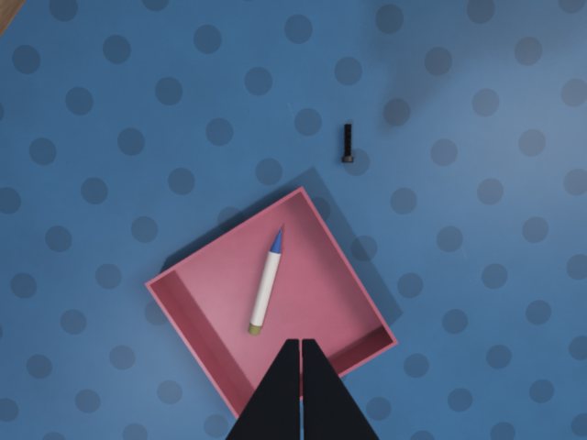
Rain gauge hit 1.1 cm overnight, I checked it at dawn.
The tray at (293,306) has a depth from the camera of 28.5 cm.
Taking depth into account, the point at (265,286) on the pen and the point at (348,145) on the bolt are 12.7 cm apart.
